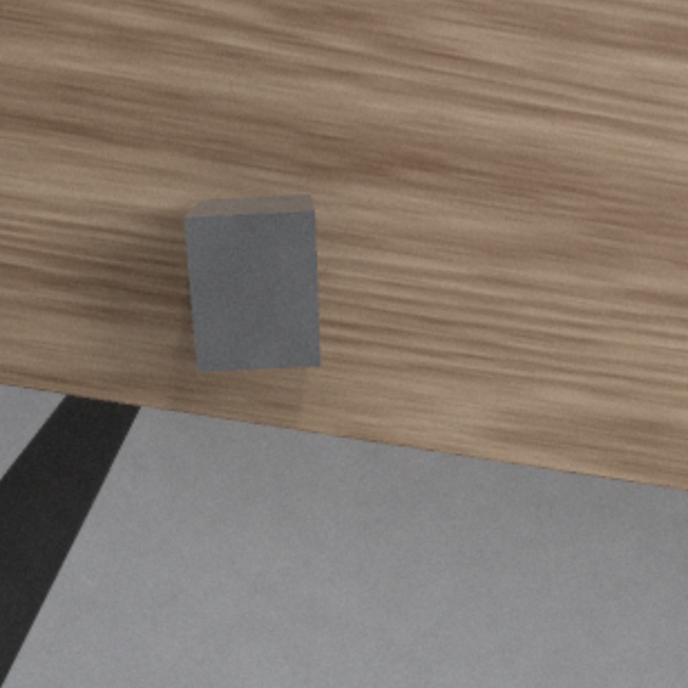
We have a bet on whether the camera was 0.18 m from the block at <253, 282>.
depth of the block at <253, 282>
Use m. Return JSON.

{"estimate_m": 0.341}

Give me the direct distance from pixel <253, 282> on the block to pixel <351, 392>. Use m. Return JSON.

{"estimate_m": 0.112}

